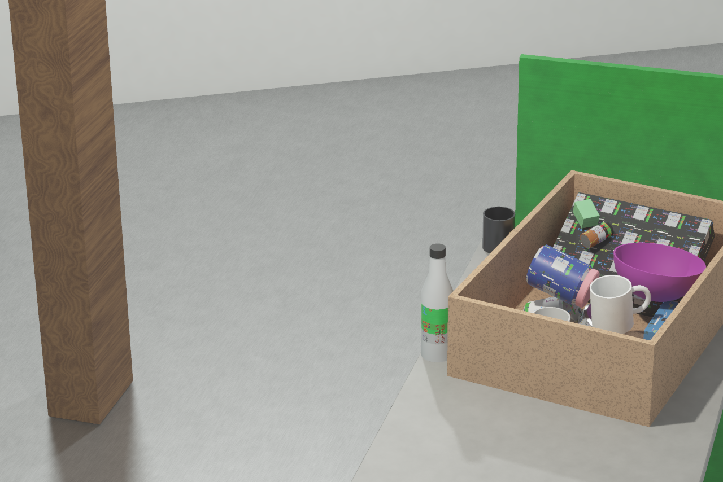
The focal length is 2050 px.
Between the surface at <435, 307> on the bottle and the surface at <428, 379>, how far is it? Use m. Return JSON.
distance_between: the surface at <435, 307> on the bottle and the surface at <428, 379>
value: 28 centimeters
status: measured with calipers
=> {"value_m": 0.28}
